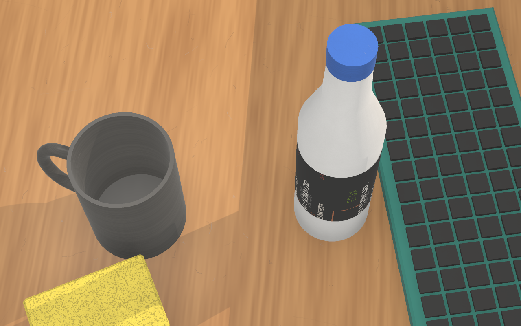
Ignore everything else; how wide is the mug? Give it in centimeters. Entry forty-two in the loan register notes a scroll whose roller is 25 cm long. 8 cm
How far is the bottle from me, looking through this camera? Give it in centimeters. 59 cm
